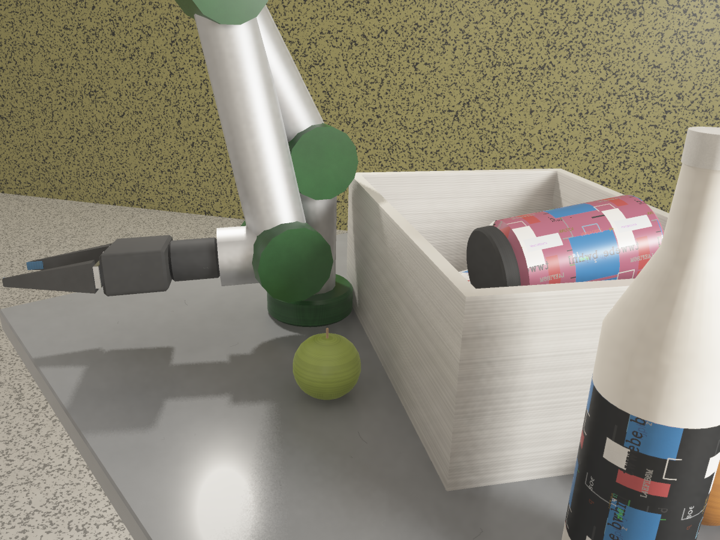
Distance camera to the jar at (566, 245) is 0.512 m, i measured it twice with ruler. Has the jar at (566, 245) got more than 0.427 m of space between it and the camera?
Yes
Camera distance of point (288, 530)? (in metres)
0.457
